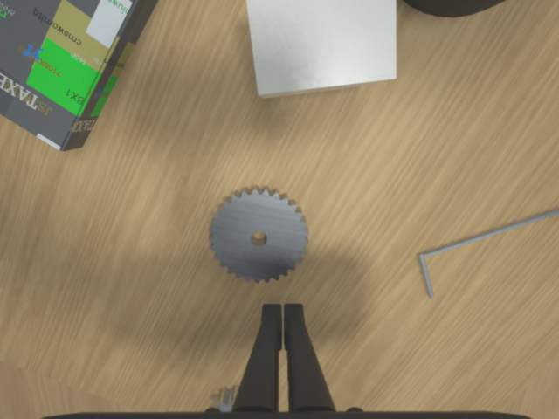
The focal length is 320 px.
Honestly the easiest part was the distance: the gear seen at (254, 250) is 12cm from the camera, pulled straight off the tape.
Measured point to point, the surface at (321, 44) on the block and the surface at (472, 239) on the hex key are 9.6cm apart.
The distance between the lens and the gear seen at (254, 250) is 12cm.
